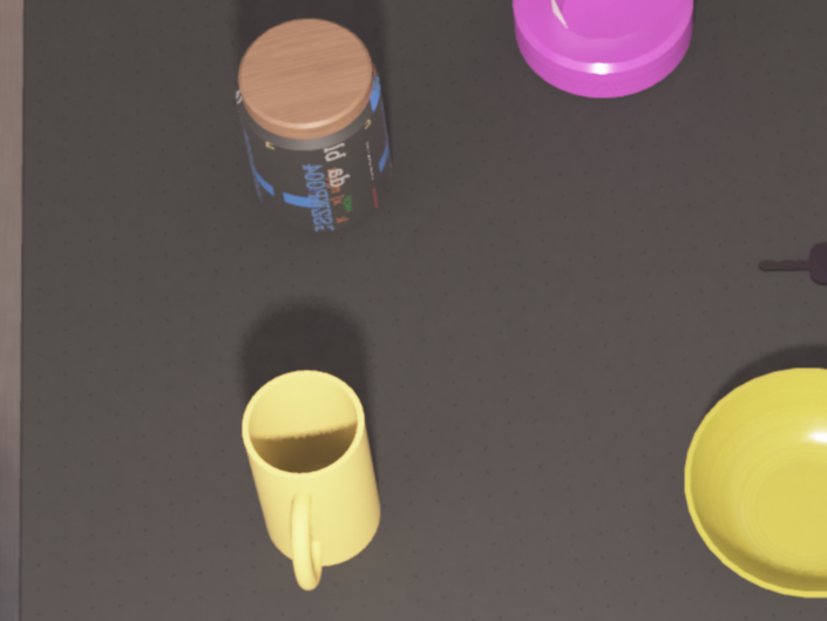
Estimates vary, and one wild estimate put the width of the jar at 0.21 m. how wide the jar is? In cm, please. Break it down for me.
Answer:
Distance ≈ 172.0 cm
Edge pixels: (244, 136), (384, 113)
Apparent size = sqrt((384 - 244)^2 + (136 - 113)^2) = 142 px
Focal length ≈ 2910 px
Actual size = distance * apparent size / focal length = 172.0 * 142 / 2910 = 8.4 cm
